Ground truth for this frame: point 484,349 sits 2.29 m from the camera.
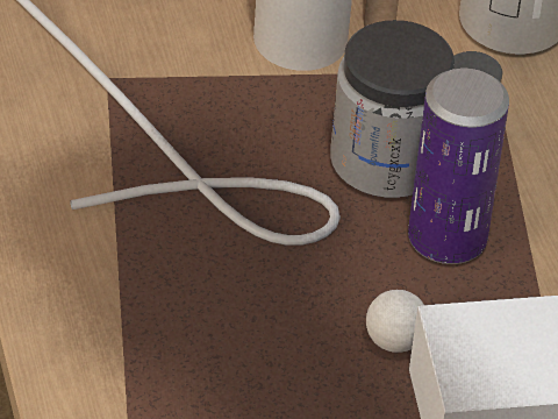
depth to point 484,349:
2.29 m
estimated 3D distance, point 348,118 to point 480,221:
0.15 m
